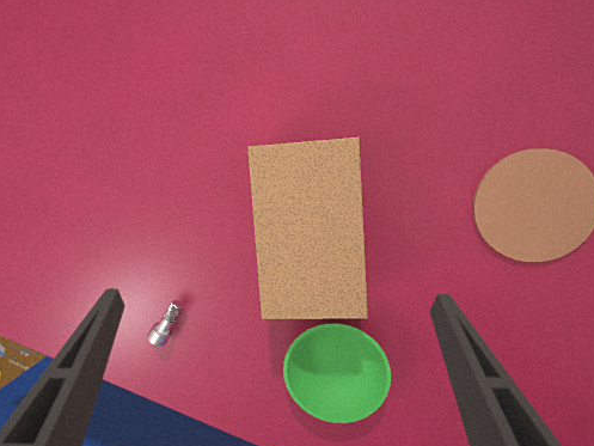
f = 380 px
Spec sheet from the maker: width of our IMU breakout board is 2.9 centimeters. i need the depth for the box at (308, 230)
26.4 centimeters.
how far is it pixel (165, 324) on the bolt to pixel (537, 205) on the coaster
31.3 centimeters.
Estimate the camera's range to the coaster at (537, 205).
29.9 centimeters.
